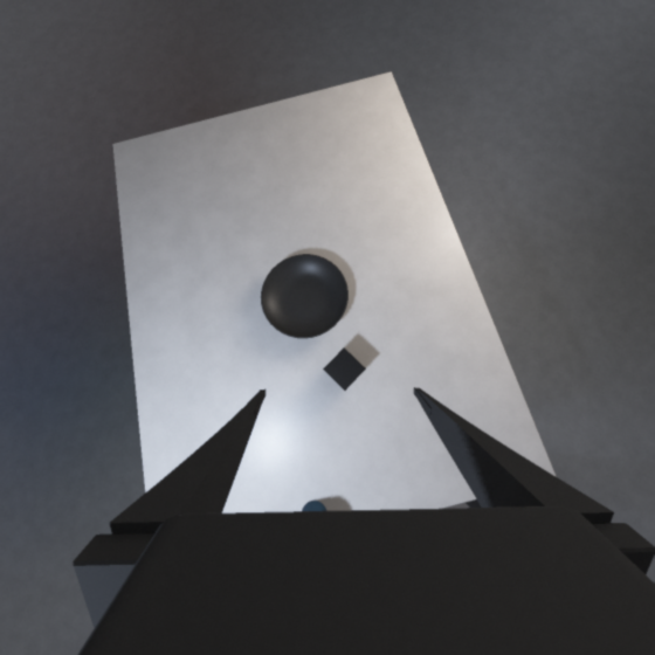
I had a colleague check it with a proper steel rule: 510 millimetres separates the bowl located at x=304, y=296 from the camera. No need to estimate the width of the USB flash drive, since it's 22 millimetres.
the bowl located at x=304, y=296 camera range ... 510 millimetres
